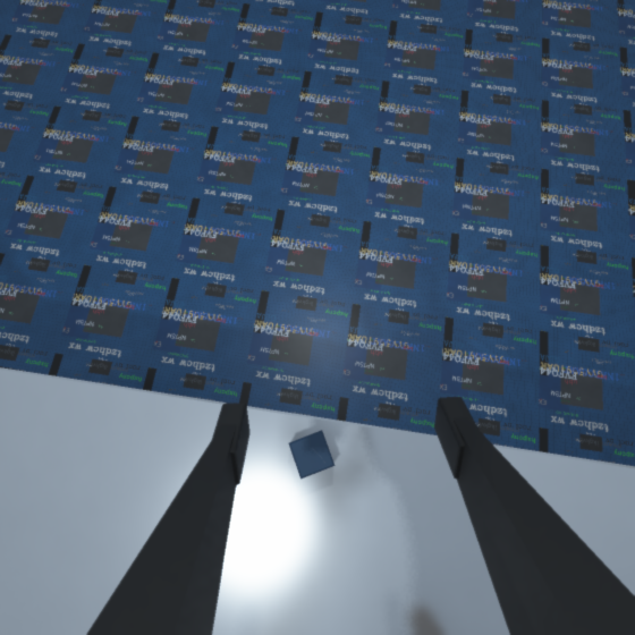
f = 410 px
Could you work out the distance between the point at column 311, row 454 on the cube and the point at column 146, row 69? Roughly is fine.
141 cm

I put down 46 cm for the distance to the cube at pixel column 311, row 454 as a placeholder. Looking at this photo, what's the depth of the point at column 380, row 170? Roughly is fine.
118 cm

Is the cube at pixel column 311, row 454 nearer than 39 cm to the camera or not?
Yes

